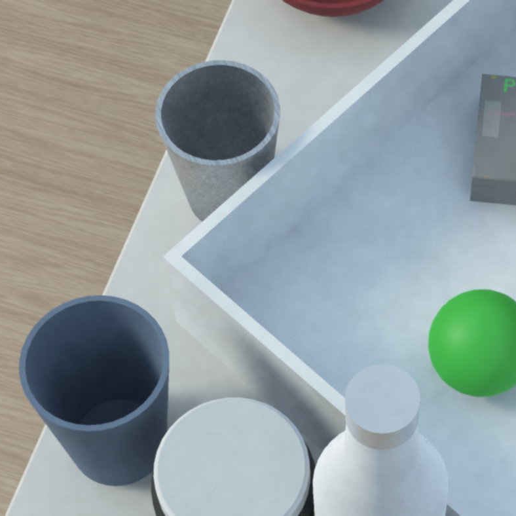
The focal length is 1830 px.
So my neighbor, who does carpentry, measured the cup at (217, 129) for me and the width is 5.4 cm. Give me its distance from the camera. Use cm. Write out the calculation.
Actual span = 5.4 cm (given)
Endpoints: (169, 155), (279, 109)
Apparent span = √((279 - 169)² + (155 - 109)²) = 119 px
Depth = focal length × actual span / apparent span = 1830 × 5.4 / 119 = 83.0 cm
